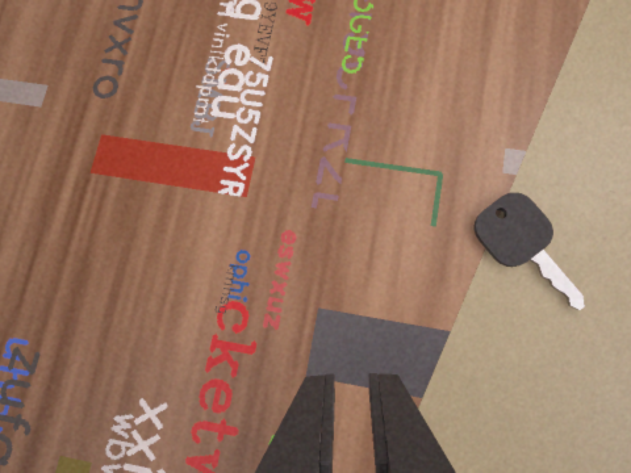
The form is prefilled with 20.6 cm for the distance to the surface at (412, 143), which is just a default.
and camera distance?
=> 16 cm.
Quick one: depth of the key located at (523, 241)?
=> 14.4 cm.
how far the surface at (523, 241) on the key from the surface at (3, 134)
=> 20.6 cm.
